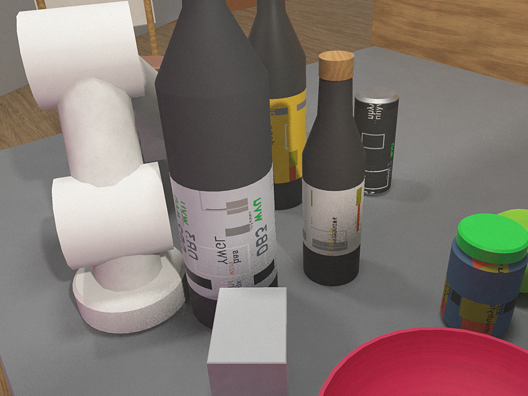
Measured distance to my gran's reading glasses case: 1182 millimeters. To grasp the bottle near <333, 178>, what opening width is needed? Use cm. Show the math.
Depth ≈ 47.5 cm
Endpoints: (302, 168), (364, 168)
Apparent span = 364 − 302 = 62 px
Focal length ≈ 510 px
Physical span = depth × apparent span ÷ focal length = 47.5 × 62 ÷ 510 = 5.8 cm
